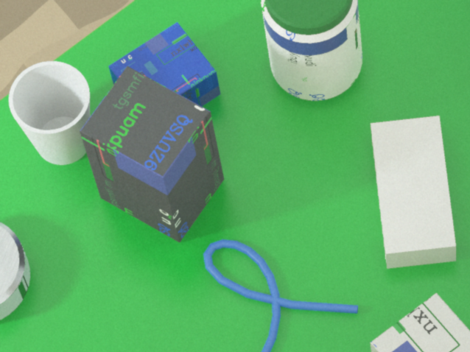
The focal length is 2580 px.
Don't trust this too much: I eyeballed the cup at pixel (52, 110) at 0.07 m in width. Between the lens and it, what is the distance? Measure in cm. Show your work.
Real size ≈ 6.3 cm
Edge pixels: (12, 113), (89, 113)
Size in the image = 89 − 12 = 77 px
Distance = focal length × real size ÷ size in the image = 2580 × 6.3 ÷ 77 = 211.1 cm
